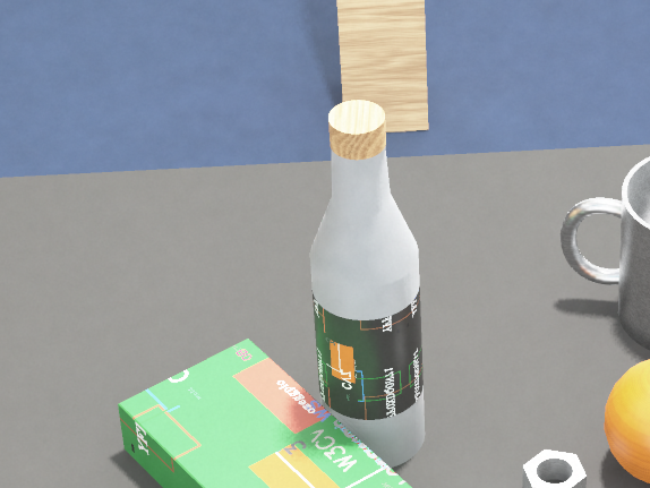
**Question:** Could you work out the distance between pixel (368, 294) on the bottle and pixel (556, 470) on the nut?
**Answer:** ~16 cm.

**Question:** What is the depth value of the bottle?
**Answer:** ~144 cm.

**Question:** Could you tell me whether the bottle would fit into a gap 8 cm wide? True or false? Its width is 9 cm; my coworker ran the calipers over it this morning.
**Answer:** False.

